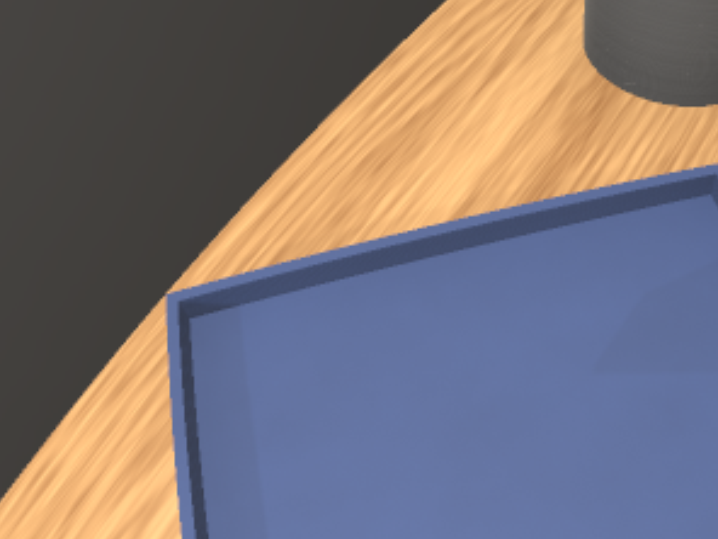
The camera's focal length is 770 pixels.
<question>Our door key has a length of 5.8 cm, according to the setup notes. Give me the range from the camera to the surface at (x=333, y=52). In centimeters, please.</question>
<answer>86.1 cm</answer>
